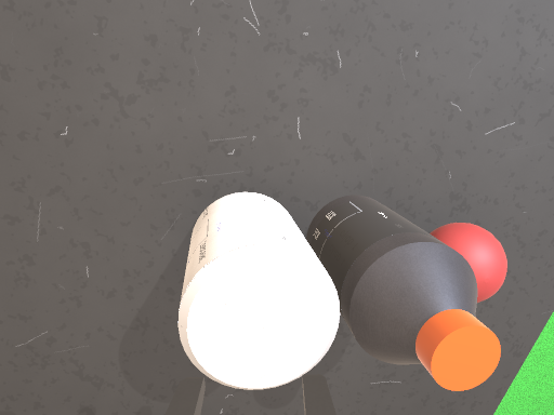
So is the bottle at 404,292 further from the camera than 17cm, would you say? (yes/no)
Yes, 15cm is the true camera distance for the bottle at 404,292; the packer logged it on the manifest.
No.
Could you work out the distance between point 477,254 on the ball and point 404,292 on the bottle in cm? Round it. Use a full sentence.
Taking depth into account, point 477,254 on the ball and point 404,292 on the bottle are 9cm apart.
